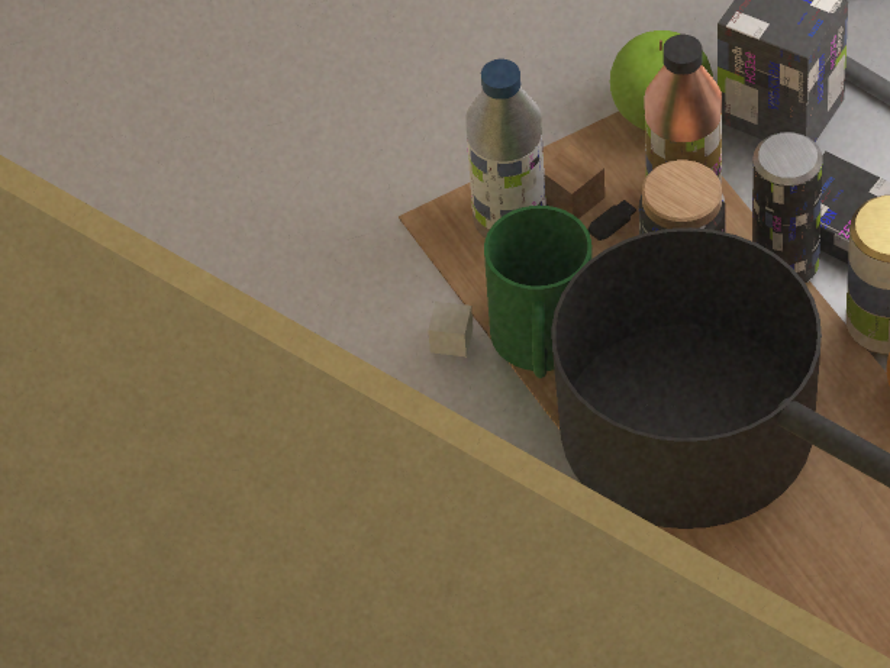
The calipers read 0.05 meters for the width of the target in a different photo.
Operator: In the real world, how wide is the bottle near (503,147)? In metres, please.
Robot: Somewhere near 0.06 meters.
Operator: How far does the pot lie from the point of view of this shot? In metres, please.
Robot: Its depth is about 2.99 meters.
